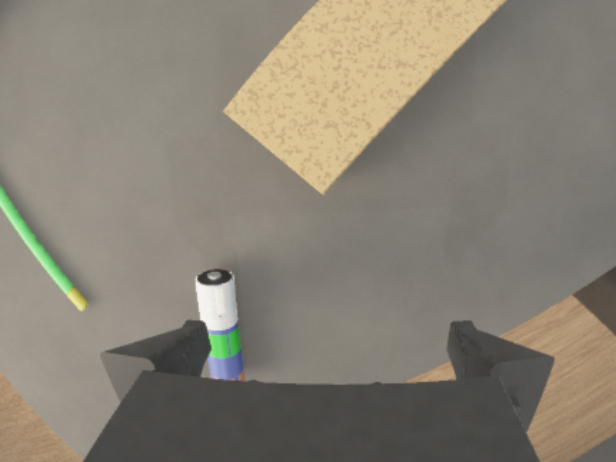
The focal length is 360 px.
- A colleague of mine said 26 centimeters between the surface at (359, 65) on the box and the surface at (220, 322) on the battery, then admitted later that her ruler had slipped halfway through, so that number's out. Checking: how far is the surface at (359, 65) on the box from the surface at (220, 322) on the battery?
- 12.4 centimeters
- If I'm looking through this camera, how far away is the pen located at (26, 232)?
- 17.1 centimeters
